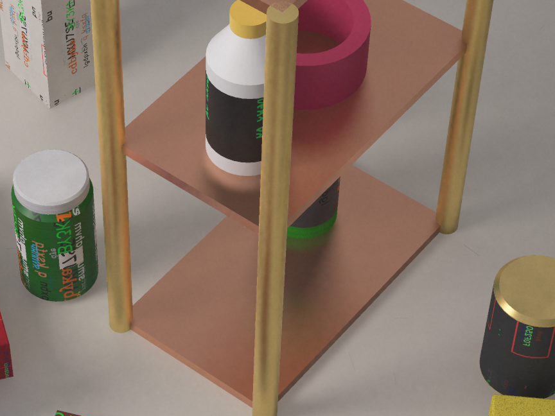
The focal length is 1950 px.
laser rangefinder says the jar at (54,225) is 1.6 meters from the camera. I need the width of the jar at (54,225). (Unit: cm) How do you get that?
Distance = 160.0 cm, as given
Endpoints: (14, 228), (95, 223)
Size in the image = sqrt((95 - 14)^2 + (228 - 223)^2) = 81 px
Actual size = distance * size in the image / focal length = 160.0 * 81 / 1950 = 6.6 cm
